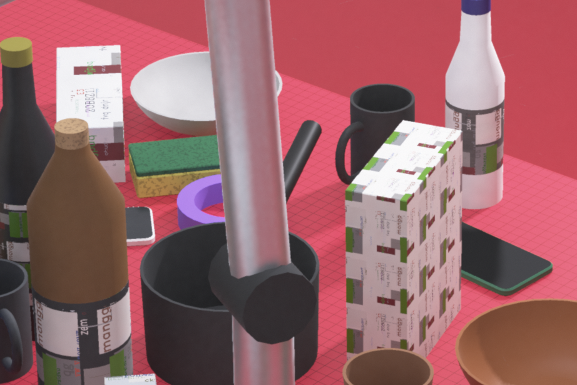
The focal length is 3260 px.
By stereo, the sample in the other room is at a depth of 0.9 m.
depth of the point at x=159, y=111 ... 3.5 m.
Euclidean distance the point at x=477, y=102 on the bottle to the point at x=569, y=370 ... 0.4 m.
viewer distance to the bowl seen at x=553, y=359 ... 3.1 m.
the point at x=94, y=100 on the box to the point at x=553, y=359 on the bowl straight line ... 0.6 m.
